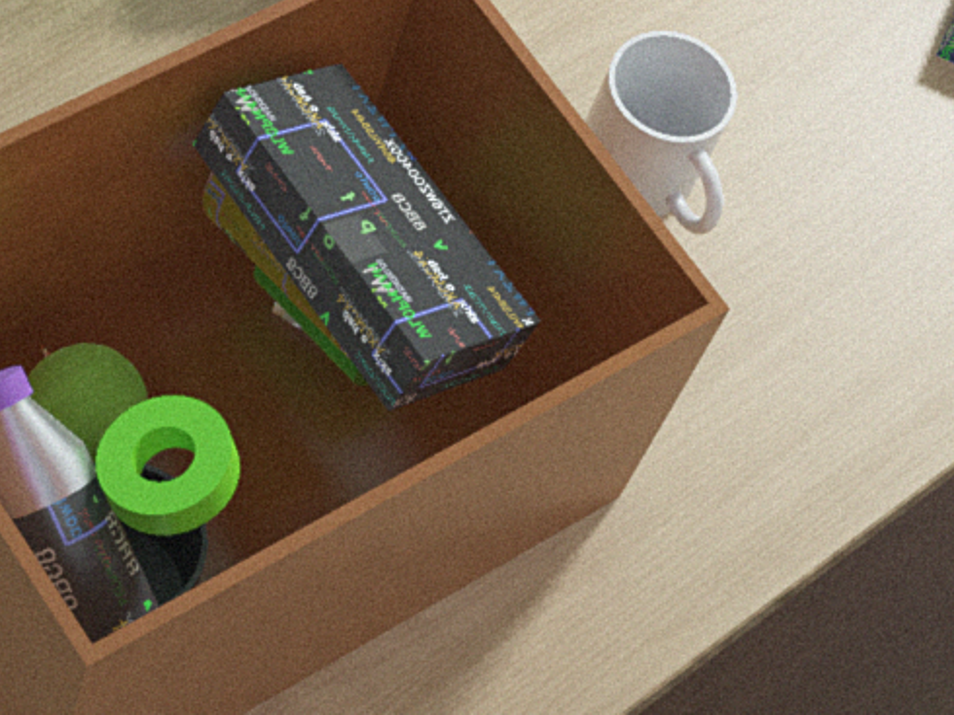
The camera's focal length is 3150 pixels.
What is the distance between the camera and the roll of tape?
4.9 feet.
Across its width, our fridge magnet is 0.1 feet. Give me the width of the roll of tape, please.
0.2 feet.
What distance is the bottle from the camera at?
5 feet.
